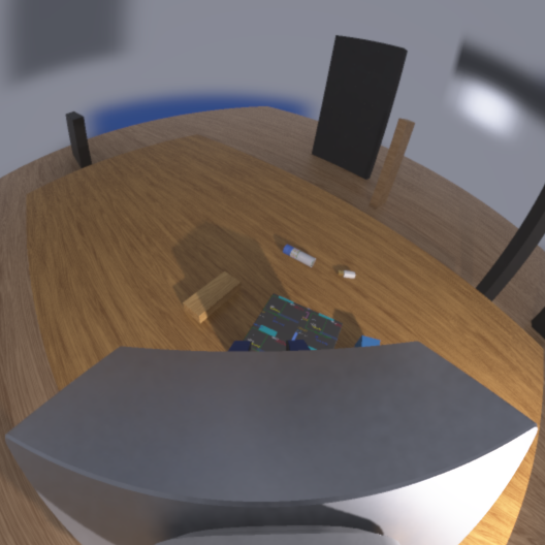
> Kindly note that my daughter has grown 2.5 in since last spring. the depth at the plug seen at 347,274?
20.8 in
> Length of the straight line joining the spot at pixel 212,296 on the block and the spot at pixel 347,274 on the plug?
11 in
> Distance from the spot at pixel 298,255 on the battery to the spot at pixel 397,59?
97.2 in
